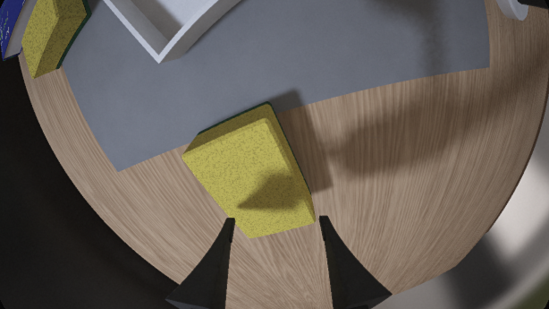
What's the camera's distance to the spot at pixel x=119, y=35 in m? 0.098m or so.
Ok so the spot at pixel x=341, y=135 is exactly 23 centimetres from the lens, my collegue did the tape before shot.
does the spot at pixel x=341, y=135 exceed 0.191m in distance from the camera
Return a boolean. True
